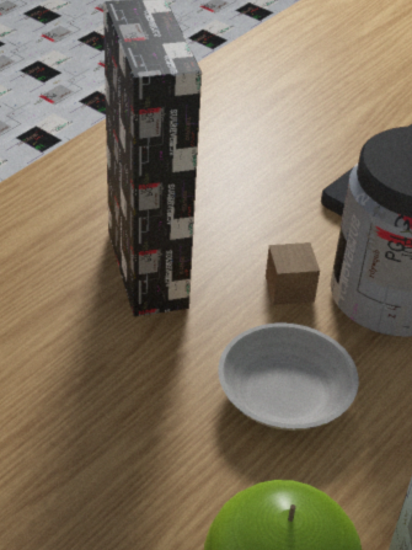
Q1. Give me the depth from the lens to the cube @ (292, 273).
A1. Roughly 63.8cm from the viewpoint.

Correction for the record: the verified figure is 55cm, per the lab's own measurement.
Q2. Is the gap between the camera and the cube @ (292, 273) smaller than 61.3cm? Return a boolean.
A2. True

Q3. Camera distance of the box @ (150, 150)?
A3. The camera is 47.7cm from the box @ (150, 150).

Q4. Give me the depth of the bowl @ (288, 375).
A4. The camera is 52.1cm from the bowl @ (288, 375).

